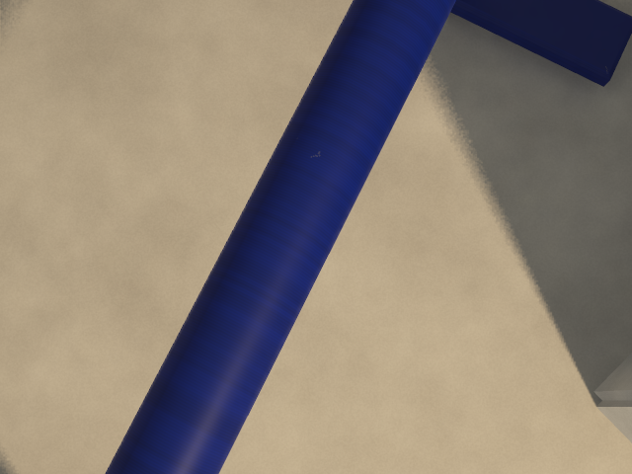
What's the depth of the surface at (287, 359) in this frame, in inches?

15 in

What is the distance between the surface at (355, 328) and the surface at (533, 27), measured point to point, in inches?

6 in

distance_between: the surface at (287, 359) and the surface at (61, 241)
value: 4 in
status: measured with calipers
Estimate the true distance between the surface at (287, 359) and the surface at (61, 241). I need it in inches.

4 in

